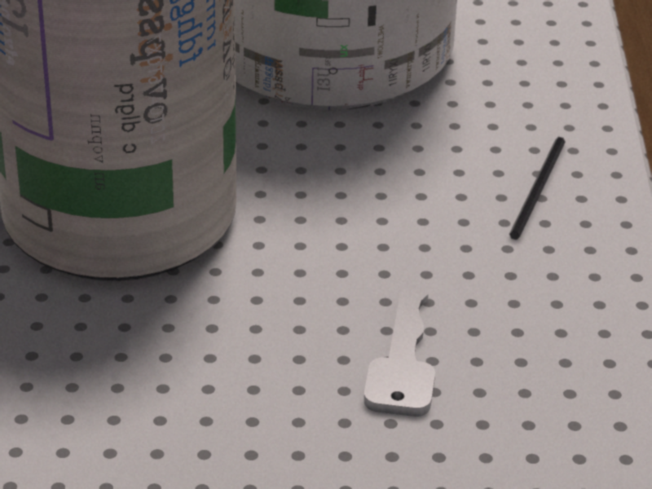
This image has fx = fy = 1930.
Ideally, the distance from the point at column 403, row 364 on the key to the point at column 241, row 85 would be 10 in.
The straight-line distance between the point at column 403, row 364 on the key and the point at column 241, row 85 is 6 in.
